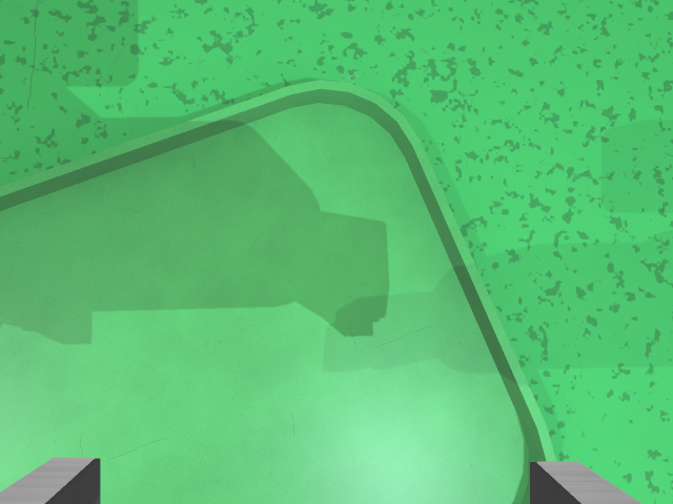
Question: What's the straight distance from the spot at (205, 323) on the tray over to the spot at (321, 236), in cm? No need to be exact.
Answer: Looks like 6 centimeters.

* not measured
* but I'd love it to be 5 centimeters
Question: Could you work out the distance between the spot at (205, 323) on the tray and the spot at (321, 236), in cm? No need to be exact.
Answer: Approximately 6 centimeters.

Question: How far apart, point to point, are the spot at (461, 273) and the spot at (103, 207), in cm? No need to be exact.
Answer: 16 centimeters

